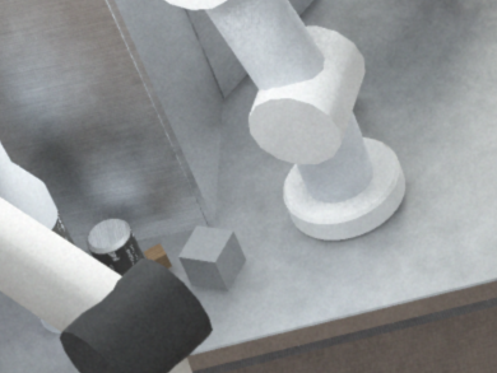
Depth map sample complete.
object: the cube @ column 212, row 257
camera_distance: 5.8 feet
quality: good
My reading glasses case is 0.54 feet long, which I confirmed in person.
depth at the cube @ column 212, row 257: 5.8 feet
